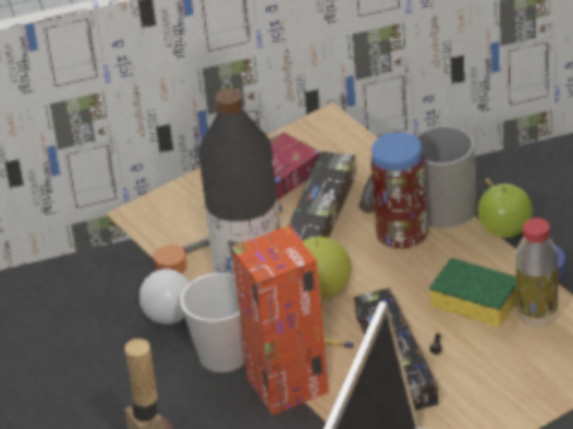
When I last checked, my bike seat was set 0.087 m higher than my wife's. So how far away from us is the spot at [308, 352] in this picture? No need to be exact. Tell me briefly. The camera sees the spot at [308, 352] at a depth of 3 m.
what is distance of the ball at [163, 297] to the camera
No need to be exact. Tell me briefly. The z-distance from the camera to the ball at [163, 297] is 3.1 m.
